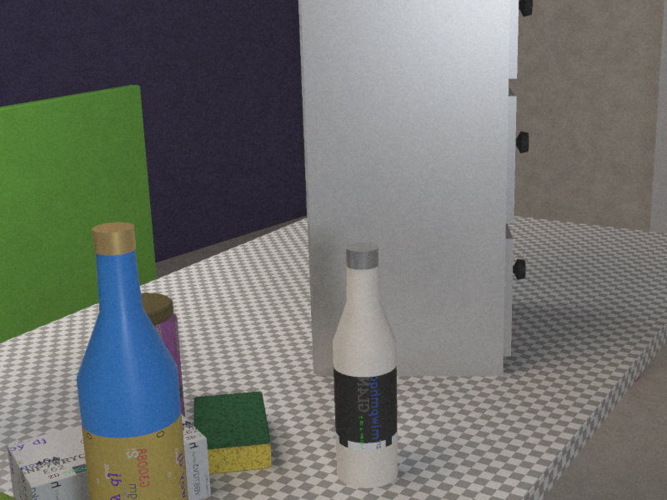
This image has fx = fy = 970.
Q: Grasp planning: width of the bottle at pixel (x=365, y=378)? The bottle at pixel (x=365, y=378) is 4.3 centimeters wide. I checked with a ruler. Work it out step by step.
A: Real span = 4.3 cm (your figure)
Answer: 4.3 cm
